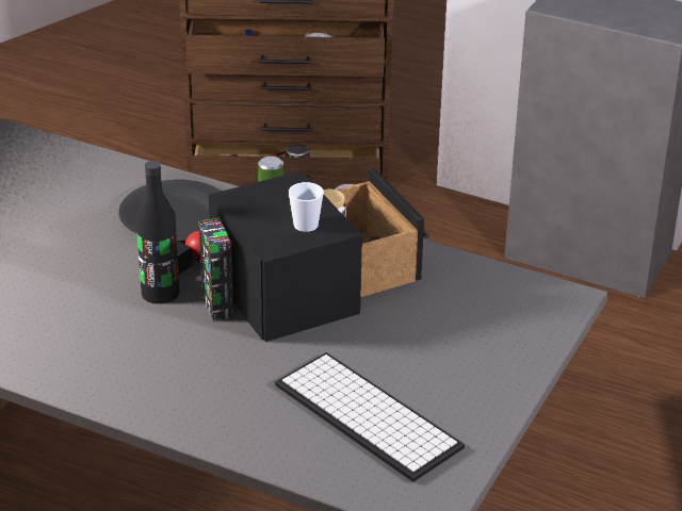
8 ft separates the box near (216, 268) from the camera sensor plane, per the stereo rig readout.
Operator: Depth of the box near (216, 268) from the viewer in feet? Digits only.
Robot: 8
